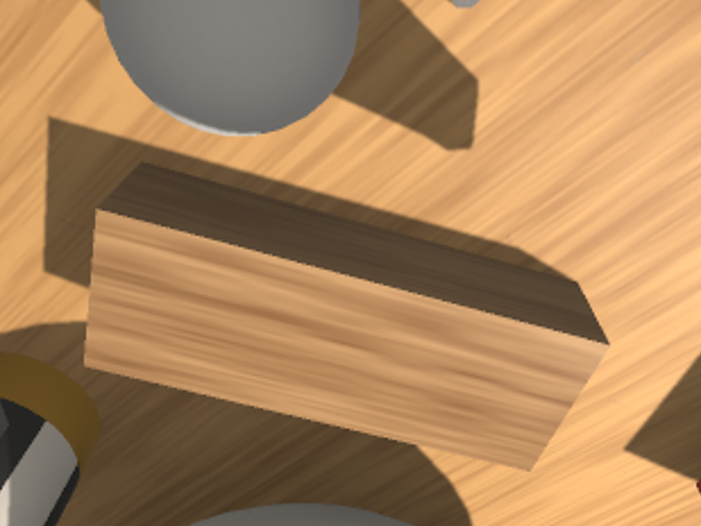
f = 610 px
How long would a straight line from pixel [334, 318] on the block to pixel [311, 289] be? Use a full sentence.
The straight-line distance between pixel [334, 318] on the block and pixel [311, 289] is 8 mm.

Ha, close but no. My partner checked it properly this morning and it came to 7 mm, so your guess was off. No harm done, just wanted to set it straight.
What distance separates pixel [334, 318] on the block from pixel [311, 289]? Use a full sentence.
Measured point to point, pixel [334, 318] on the block and pixel [311, 289] are 7 mm apart.

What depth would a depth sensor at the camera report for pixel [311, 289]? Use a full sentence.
The range from the camera to pixel [311, 289] is 102 mm.

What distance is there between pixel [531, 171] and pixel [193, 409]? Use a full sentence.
Measured point to point, pixel [531, 171] and pixel [193, 409] are 94 mm apart.

